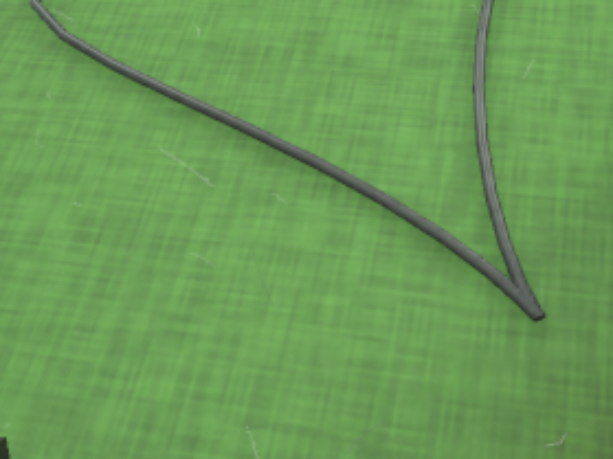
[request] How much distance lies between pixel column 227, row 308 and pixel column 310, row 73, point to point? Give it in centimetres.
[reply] Approximately 9.2 centimeters
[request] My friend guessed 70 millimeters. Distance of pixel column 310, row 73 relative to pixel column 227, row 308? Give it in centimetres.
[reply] Approximately 9.2 centimeters
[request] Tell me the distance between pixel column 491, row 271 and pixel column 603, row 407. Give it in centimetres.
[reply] Approximately 4.8 centimeters
